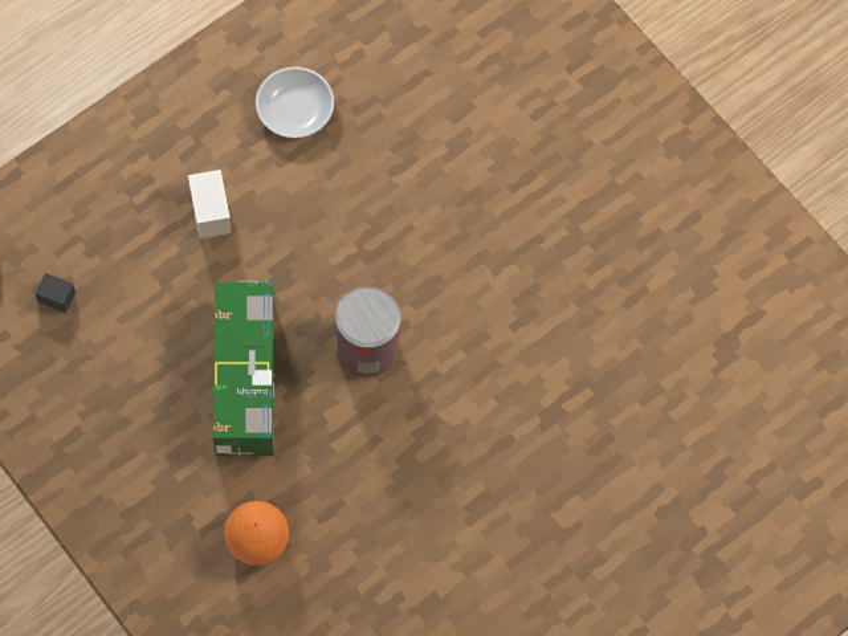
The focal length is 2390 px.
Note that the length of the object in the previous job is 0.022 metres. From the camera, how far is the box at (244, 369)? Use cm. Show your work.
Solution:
True span ≈ 20.0 cm
Edge pixels: (243, 282), (243, 455)
Span in pixels = 455 - 282 = 173 px
Depth = focal length × true span / span in pixels = 2390 × 20.0 / 173 = 276.3 cm
